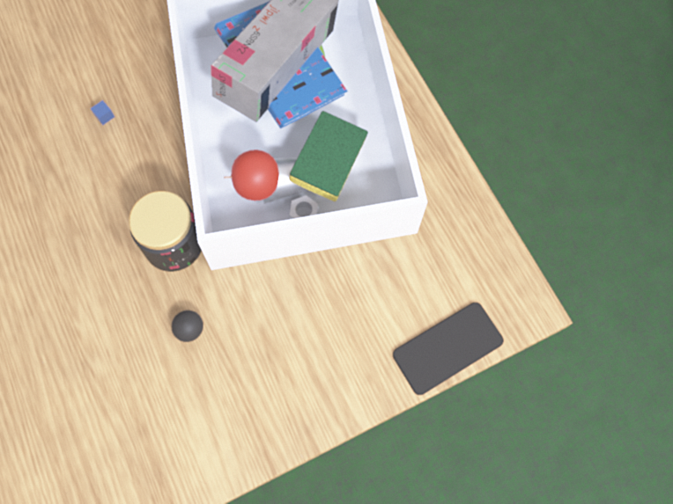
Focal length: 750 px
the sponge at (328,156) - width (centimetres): 7.4
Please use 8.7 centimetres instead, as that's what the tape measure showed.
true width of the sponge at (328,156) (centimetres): 8.7
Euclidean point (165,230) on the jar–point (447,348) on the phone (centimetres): 48.1
